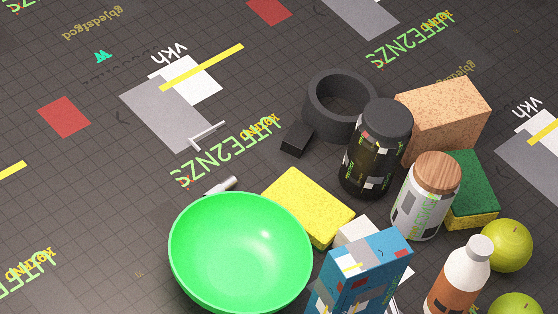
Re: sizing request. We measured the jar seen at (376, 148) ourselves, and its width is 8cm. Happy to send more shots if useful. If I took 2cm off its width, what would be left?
It works out to 6cm.
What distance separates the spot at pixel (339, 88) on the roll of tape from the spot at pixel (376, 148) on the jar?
Straight line: 23cm.
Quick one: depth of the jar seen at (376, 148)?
The camera is 162cm from the jar seen at (376, 148).
